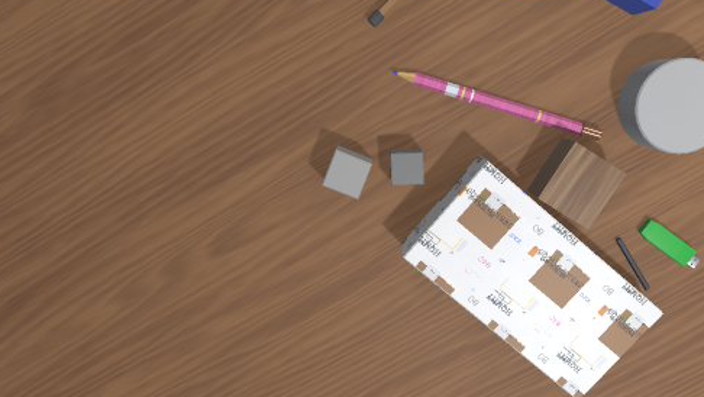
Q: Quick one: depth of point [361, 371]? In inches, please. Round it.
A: Around 17 inches.
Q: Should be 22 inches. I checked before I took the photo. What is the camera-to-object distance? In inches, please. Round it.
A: 22 inches.
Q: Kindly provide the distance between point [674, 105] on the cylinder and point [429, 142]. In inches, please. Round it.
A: Around 7 inches.
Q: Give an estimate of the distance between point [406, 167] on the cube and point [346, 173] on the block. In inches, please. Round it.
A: Around 2 inches.
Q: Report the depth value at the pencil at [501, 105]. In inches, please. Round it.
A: Around 20 inches.
